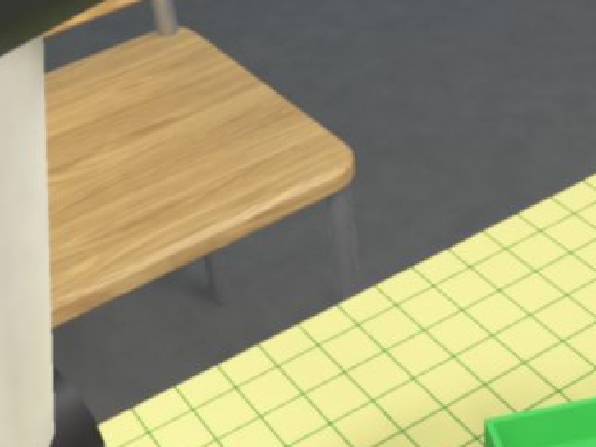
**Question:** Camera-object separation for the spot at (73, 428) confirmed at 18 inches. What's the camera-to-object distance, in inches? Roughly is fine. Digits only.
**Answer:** 18

